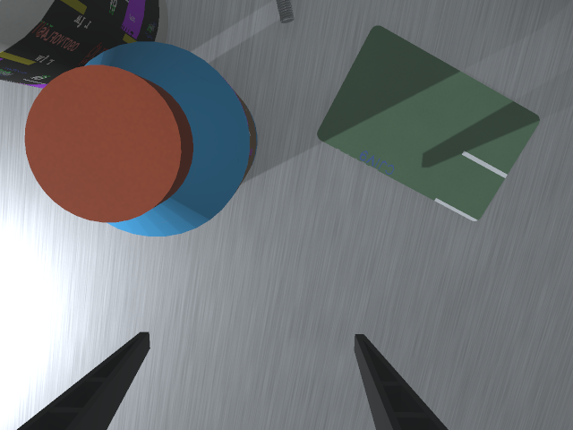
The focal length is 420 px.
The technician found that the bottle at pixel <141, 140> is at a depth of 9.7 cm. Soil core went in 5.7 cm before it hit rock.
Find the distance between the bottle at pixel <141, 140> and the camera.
9.7 cm
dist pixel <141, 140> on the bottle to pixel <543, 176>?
~22.5 cm
